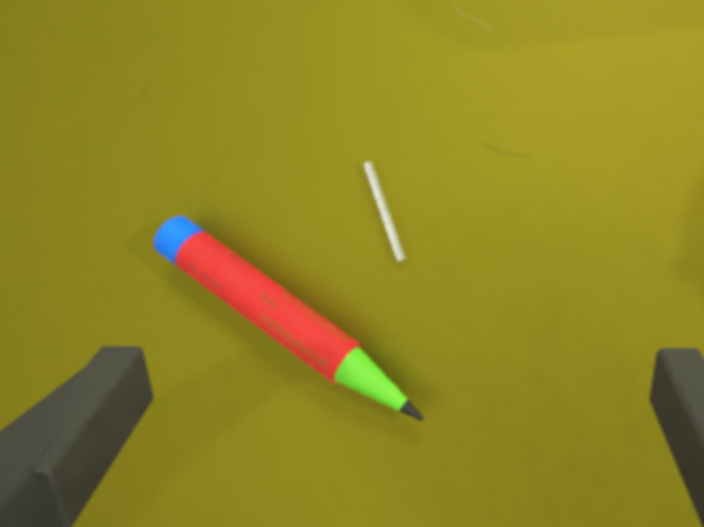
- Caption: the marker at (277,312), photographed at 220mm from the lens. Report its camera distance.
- 220mm
